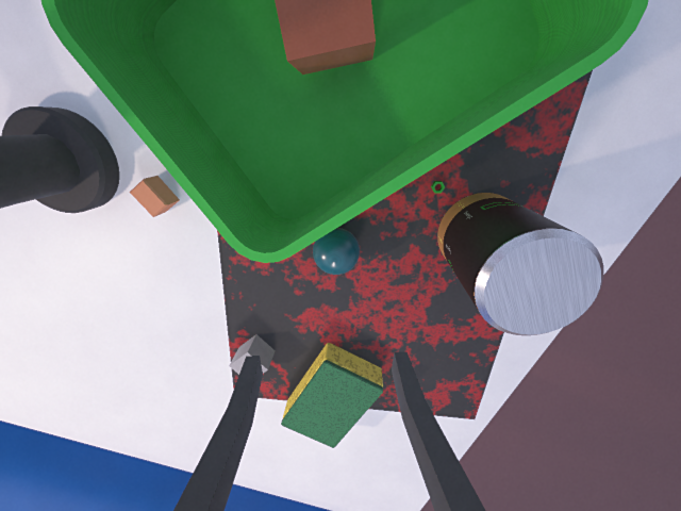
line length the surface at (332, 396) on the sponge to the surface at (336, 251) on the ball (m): 0.17
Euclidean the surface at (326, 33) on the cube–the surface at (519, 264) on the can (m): 0.18
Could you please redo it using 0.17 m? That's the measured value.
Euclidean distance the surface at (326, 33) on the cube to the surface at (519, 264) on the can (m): 0.17
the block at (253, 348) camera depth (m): 0.31
